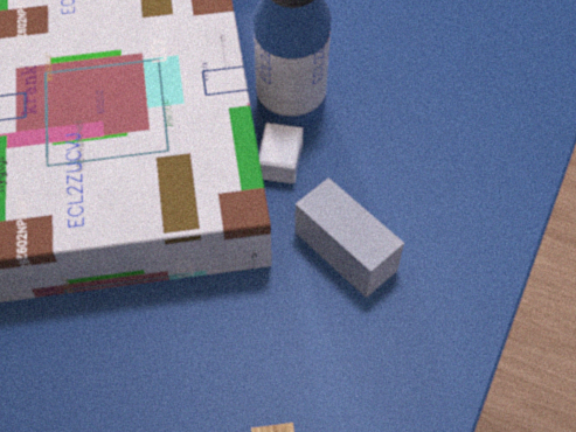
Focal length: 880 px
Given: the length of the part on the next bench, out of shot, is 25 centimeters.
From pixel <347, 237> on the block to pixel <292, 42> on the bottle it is 11.5 centimeters.
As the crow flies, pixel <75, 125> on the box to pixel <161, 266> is 9.9 centimeters.
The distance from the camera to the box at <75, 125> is 51.3 centimeters.
